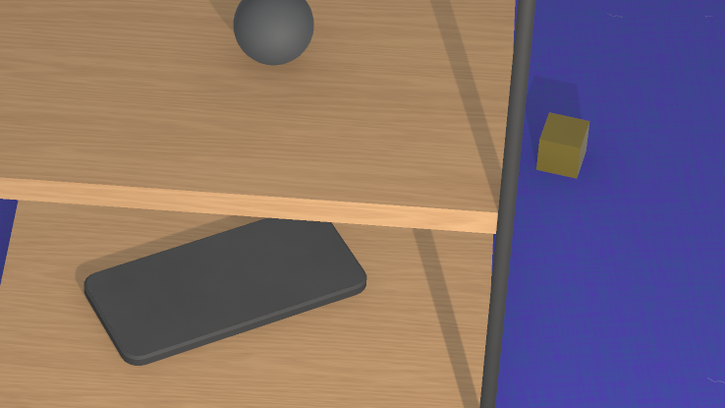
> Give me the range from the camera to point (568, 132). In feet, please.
It's 6 feet away.
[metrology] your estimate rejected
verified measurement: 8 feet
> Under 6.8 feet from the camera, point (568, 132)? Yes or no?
No.
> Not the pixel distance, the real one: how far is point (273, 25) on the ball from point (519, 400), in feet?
Straight line: 1.2 feet.
